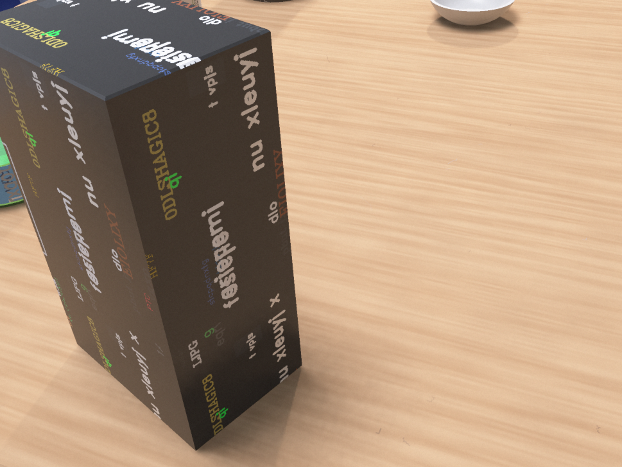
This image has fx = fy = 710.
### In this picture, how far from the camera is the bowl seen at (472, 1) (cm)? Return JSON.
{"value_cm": 66.9}

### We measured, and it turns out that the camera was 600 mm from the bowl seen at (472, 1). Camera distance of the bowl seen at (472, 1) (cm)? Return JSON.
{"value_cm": 60}

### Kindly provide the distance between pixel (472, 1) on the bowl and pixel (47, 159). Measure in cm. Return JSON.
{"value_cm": 46.9}

